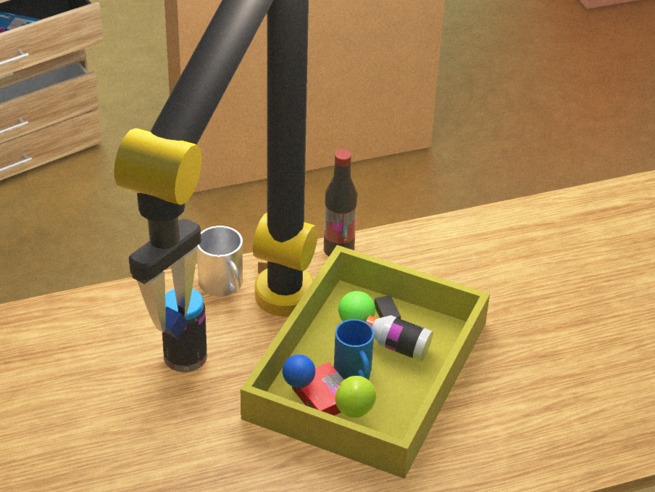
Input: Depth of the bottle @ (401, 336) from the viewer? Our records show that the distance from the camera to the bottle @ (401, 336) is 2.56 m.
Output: 2.56 m
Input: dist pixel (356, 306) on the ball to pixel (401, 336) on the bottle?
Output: 0.1 m
